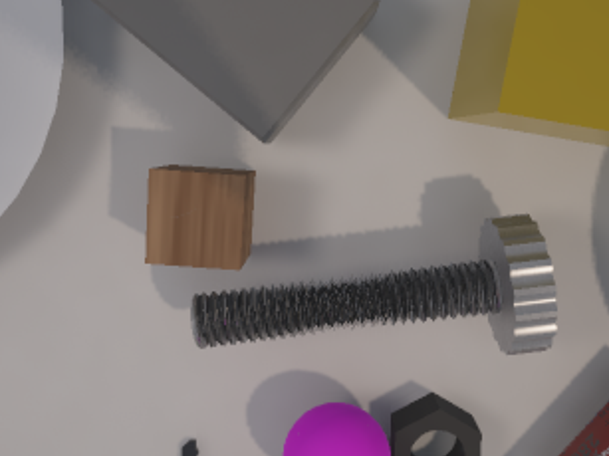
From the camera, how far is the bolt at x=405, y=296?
0.223 m.
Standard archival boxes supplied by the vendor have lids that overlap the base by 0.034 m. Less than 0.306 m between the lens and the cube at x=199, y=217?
Yes.
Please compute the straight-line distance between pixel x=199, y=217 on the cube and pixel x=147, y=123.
0.051 m.
